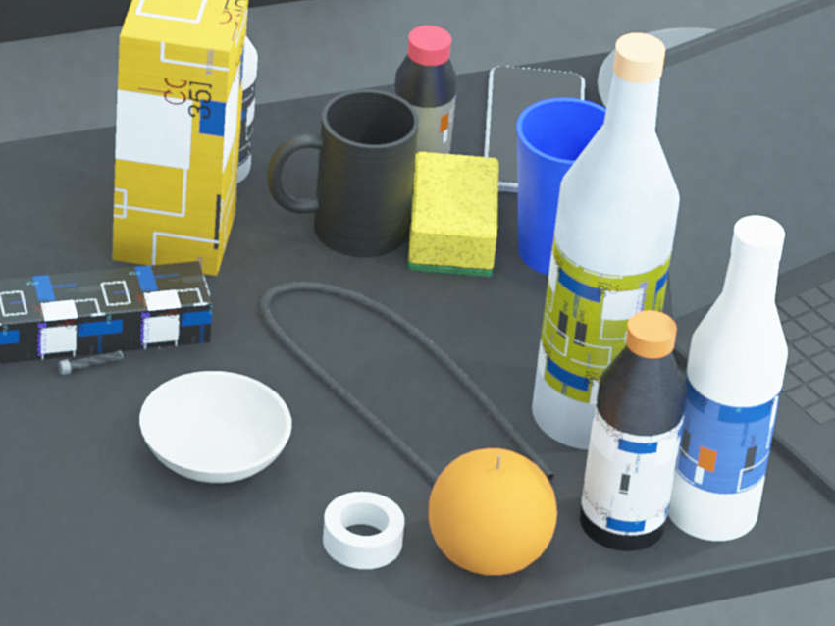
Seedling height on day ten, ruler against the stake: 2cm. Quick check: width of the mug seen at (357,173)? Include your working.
Distance from the camera ≈ 246.0 cm
Endpoints: (269, 164), (412, 178)
Size in the image = √((412 − 269)² + (178 − 164)²) = 144 px
Focal length ≈ 3540 px
Physical size = distance from the camera × size in the image ÷ focal length = 246.0 × 144 ÷ 3540 = 10.0 cm
